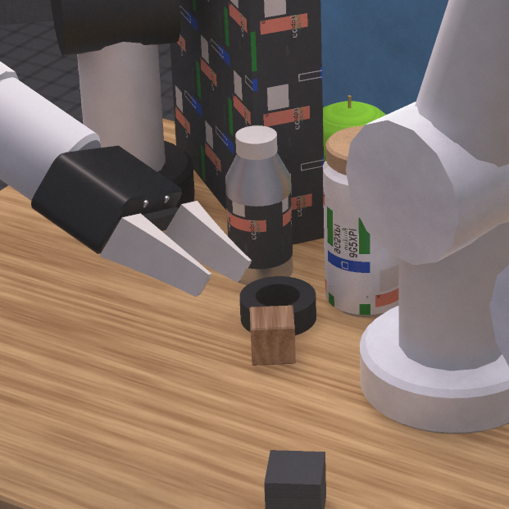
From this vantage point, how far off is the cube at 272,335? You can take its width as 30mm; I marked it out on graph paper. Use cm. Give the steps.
Real span ~ 3.0 cm (from the question)
Edges: (251, 336), (295, 334)
Span in the image = sqrt((295 - 251)**2 + (336 - 334)**2) = 44 px
Focal length ~ 1930 px
Depth = focal length * real span / span in the image = 1930 * 3.0 / 44 = 131.6 cm
